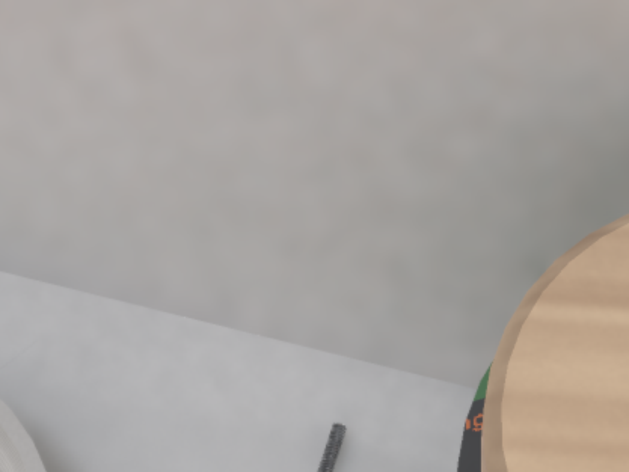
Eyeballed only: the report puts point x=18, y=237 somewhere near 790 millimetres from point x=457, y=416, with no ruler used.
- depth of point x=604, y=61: 216 millimetres.
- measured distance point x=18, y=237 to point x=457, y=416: 92 millimetres.
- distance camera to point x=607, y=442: 180 millimetres.
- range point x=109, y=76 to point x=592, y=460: 113 millimetres.
